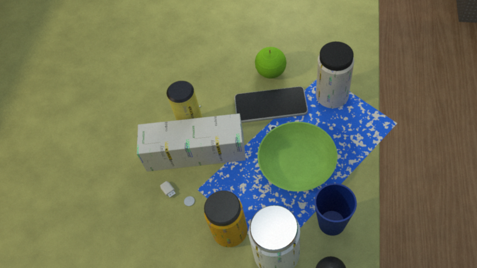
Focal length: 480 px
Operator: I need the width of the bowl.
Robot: Looks like 16 cm.
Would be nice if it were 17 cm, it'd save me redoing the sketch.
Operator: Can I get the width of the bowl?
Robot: The bowl: about 16 cm.
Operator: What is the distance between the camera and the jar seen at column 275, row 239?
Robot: It's roughly 77 cm from the lens.
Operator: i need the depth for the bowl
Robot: Approximately 100 cm.
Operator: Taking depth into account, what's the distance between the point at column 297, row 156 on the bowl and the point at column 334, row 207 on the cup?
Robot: Approximately 14 cm.
